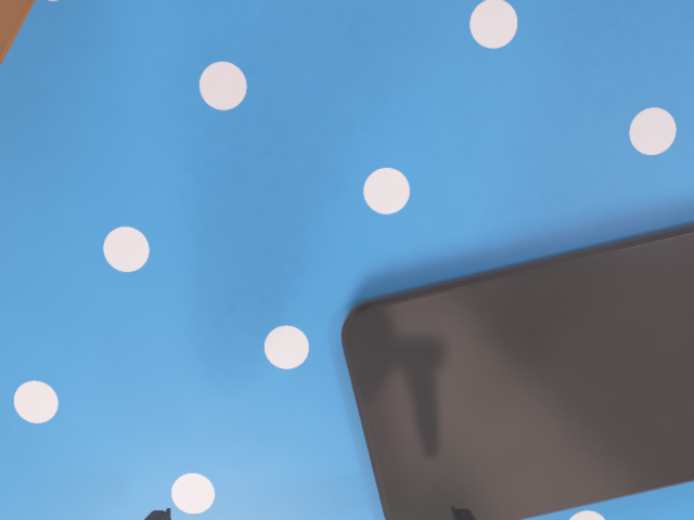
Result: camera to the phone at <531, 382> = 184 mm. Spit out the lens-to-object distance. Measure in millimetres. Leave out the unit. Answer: 184
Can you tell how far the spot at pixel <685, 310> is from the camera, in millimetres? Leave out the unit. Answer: 181
